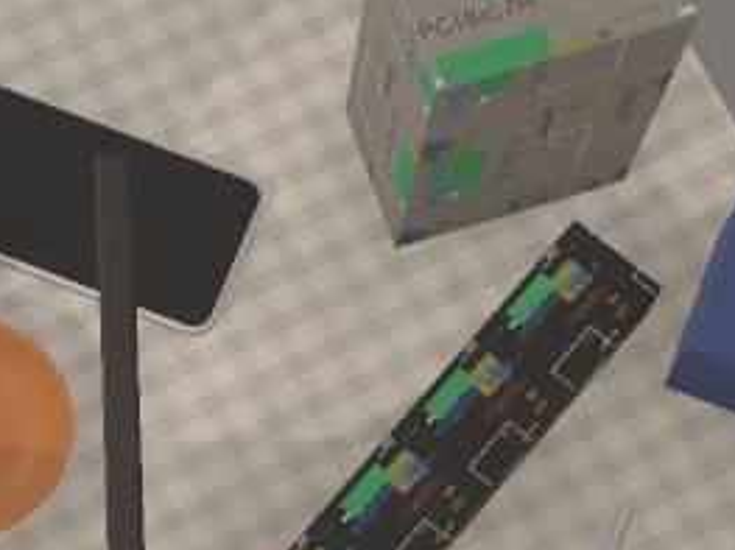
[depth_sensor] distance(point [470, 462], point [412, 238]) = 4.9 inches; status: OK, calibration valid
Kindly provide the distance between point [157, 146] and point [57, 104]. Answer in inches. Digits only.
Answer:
2.1
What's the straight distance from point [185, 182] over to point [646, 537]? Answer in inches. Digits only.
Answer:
10.7
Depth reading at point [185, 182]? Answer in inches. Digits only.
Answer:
50.1
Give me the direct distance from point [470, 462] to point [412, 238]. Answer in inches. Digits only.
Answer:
4.9
